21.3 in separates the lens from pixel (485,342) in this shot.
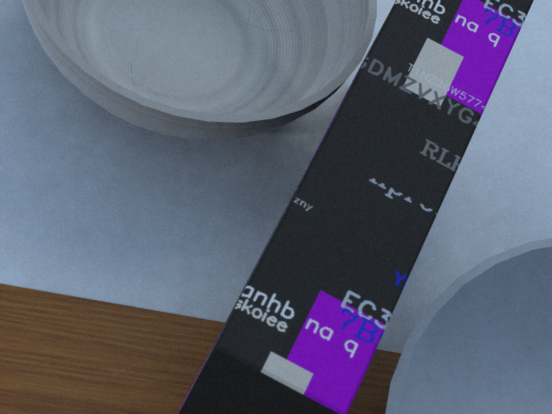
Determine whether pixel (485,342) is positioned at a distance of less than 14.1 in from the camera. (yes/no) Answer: no
